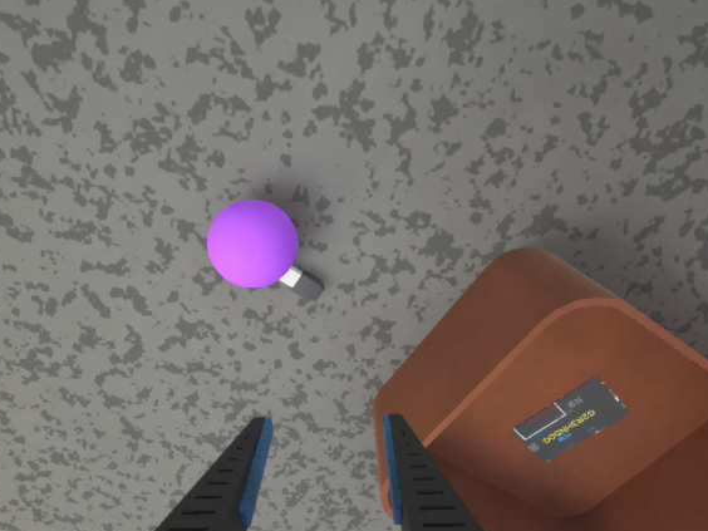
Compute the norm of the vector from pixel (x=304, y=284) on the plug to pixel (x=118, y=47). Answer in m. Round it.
0.19 m

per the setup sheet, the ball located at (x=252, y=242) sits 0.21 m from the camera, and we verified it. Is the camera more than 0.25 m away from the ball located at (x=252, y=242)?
no

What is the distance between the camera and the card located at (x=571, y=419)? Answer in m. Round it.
0.33 m

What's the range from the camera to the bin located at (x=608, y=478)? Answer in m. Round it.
0.36 m

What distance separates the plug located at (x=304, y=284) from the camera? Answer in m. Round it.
0.27 m

